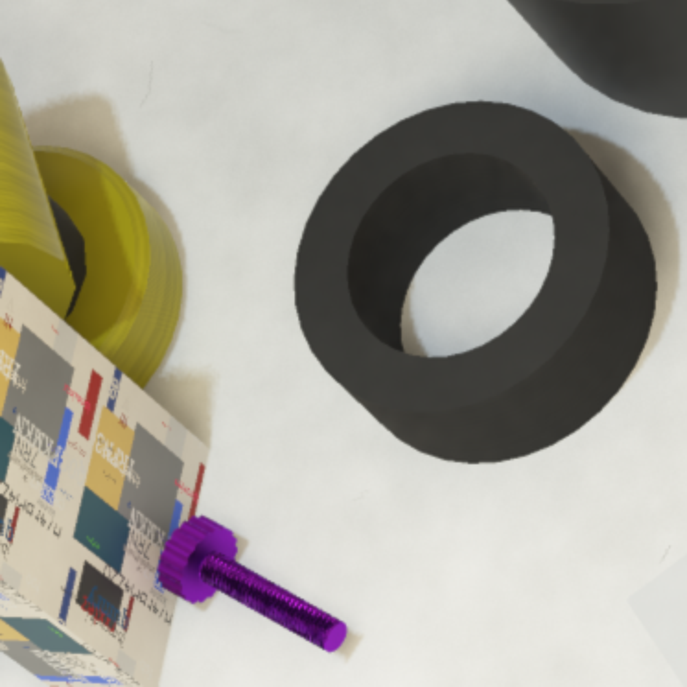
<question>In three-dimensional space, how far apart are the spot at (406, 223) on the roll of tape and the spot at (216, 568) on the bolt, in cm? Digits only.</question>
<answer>14</answer>
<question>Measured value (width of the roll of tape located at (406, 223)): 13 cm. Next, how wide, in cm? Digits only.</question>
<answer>13</answer>
